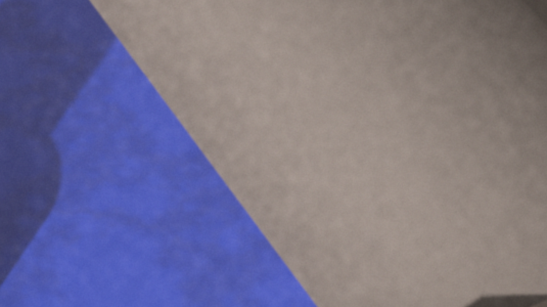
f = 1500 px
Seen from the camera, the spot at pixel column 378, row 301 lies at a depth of 255 mm.
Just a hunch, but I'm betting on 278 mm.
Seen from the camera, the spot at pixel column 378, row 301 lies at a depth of 255 mm.
